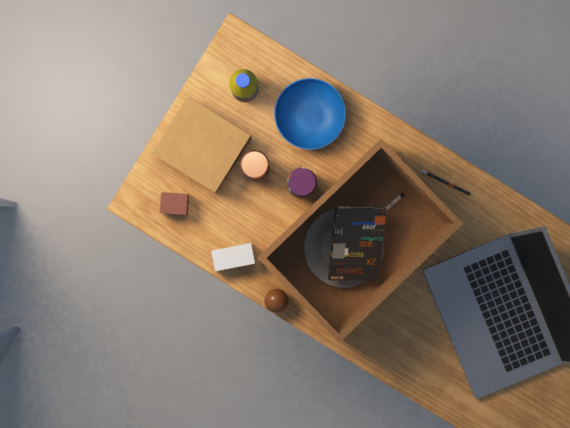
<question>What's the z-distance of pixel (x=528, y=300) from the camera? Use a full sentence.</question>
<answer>The distance between the lens and pixel (x=528, y=300) is 3.1 m.</answer>
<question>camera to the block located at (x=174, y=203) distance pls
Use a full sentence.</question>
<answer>Seen from the camera, the block located at (x=174, y=203) lies at a depth of 3.1 m.</answer>
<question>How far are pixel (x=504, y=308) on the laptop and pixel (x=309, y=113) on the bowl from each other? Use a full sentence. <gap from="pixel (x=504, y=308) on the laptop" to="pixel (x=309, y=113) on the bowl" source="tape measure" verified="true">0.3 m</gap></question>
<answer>The Euclidean distance from pixel (x=504, y=308) on the laptop to pixel (x=309, y=113) on the bowl measures 0.3 m.</answer>
